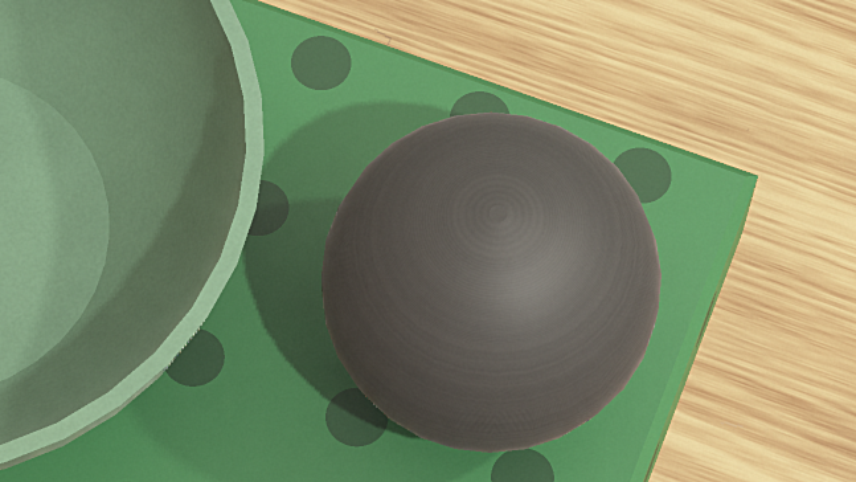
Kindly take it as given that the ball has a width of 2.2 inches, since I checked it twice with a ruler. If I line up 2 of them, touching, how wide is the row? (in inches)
It works out to 4.4 inches.
